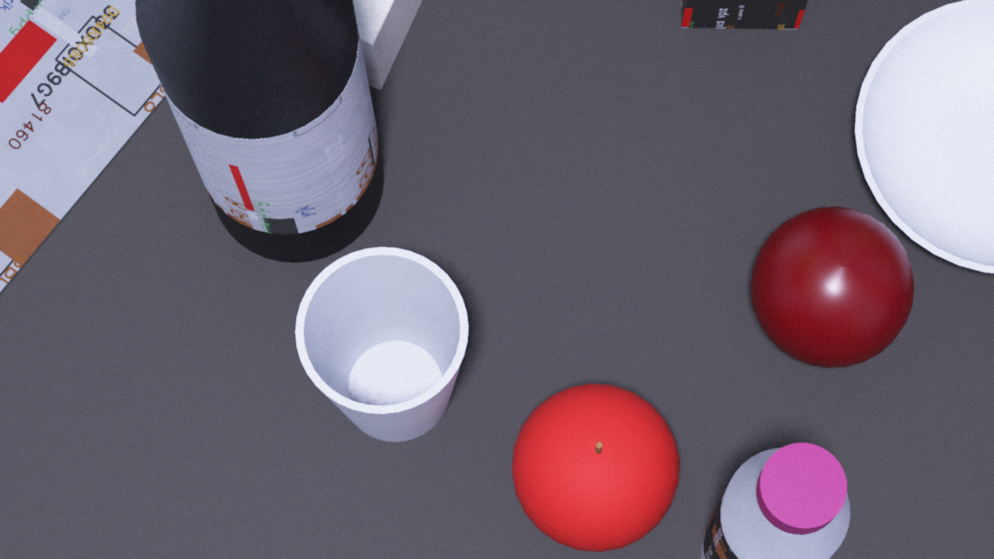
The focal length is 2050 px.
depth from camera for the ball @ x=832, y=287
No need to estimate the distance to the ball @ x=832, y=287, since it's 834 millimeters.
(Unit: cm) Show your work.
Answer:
Depth = 83.4 cm (as stated)
There's nothing to calculate: the depth is 83.4 cm.
